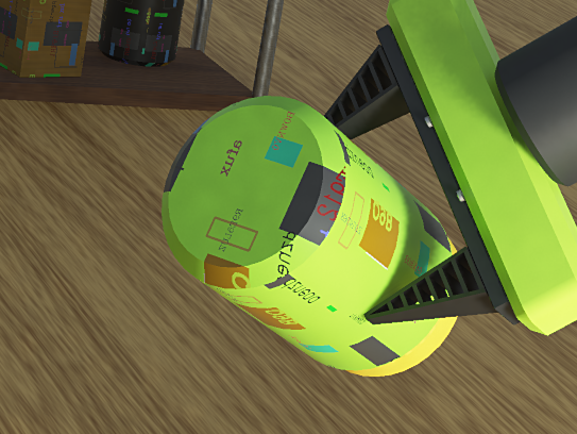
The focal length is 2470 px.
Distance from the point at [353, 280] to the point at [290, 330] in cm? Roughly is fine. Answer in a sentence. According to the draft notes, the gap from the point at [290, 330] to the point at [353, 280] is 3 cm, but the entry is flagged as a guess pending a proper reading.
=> The distance is about 4 cm.
